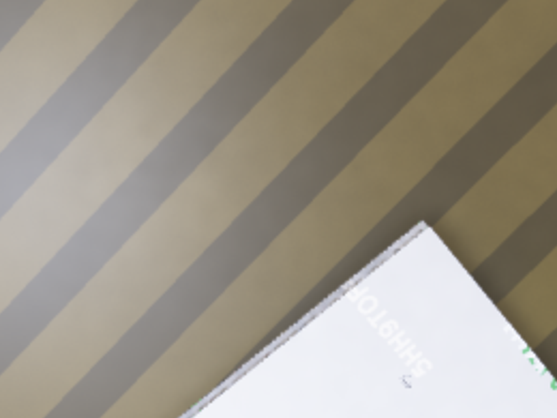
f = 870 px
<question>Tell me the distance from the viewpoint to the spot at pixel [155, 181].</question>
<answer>about 24.7 cm</answer>
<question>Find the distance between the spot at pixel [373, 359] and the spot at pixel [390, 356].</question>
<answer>about 0.5 cm</answer>
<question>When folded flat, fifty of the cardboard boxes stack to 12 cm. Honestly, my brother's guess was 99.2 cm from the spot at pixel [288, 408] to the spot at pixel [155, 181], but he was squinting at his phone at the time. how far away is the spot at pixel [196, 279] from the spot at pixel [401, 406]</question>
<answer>about 7 cm</answer>
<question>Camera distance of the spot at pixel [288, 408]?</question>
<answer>about 25.1 cm</answer>
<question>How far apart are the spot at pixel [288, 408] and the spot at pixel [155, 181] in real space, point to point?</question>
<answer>about 7.6 cm</answer>
